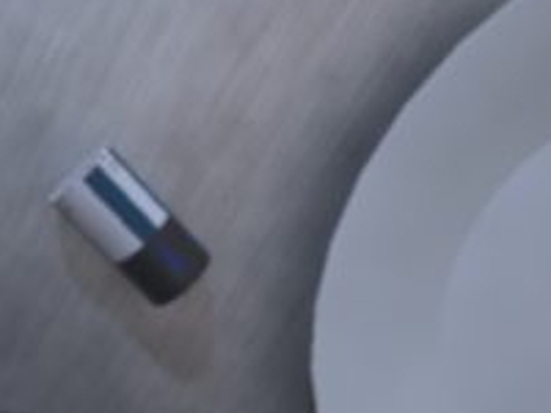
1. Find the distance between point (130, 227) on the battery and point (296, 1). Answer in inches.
3 in.
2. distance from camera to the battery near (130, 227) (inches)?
8 in.
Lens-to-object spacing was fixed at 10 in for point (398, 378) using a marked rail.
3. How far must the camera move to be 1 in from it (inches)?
9 in.
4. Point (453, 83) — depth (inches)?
9 in.
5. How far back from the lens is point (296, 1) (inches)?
9 in.
